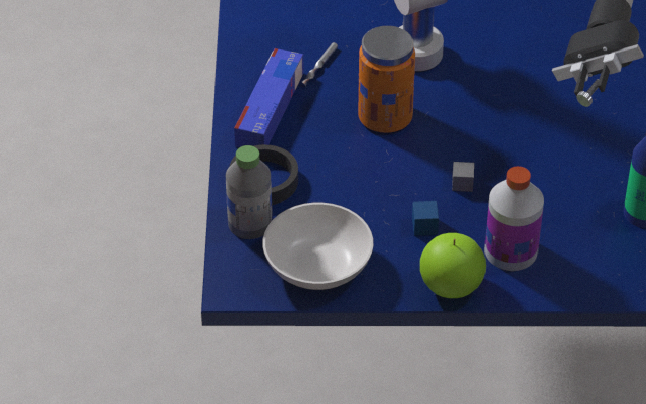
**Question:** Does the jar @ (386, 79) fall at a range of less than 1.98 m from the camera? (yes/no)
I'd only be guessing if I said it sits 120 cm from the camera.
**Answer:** no

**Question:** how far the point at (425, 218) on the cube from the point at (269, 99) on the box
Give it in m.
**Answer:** Close to 0.31 m.

